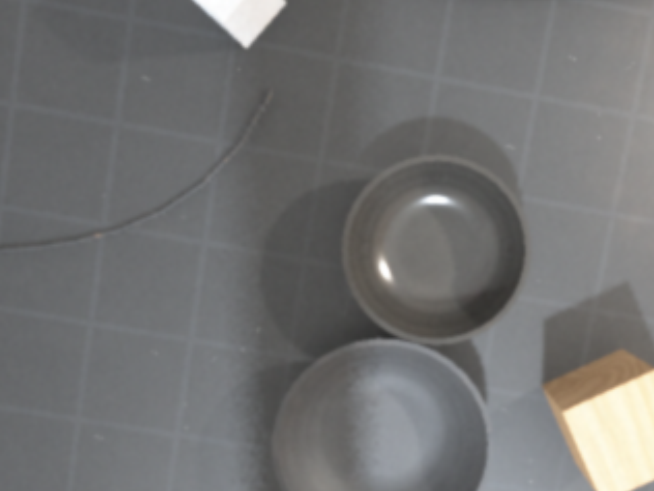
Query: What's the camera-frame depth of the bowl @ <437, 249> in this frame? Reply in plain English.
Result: Seen from the camera, the bowl @ <437, 249> lies at a depth of 33.1cm.
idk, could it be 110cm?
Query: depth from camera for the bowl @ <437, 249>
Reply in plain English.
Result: Measured from the camera, the bowl @ <437, 249> is 33.1cm away.
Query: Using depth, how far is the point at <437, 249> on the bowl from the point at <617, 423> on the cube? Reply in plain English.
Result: A string stretched from the point at <437, 249> on the bowl to the point at <617, 423> on the cube would measure 12.9cm.
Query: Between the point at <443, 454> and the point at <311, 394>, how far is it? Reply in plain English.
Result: A straight line from the point at <311, 394> to the point at <443, 454> would be 8.1cm long.
